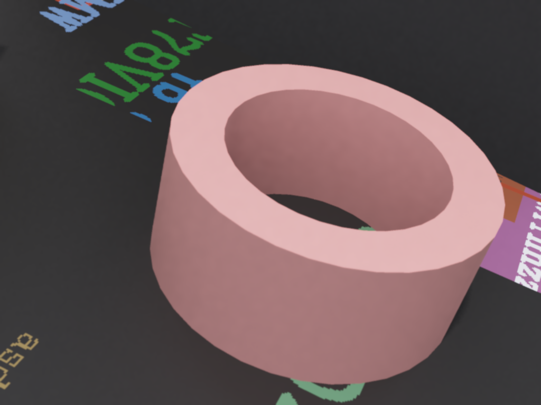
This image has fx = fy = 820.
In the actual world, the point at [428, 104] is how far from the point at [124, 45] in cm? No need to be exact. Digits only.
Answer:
14
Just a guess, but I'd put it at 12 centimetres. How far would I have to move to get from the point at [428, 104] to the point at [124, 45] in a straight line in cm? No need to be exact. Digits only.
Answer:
14
